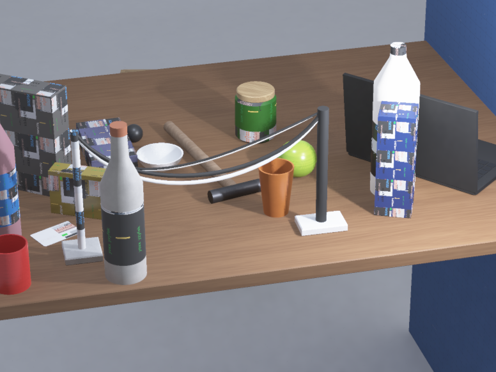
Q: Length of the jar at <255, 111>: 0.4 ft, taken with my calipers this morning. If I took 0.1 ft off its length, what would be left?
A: It works out to 0.3 ft.
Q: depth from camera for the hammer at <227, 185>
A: It's 9.1 ft away.
